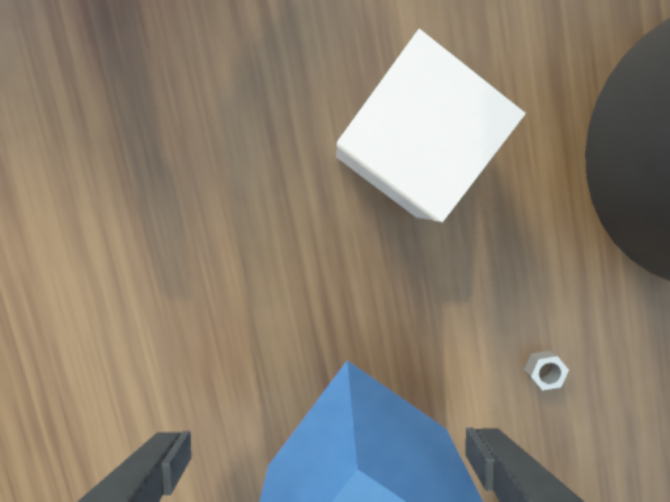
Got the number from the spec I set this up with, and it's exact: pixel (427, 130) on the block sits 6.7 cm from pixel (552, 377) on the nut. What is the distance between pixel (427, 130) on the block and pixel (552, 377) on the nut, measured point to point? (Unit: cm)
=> 6.7
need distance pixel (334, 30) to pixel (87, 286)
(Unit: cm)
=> 8
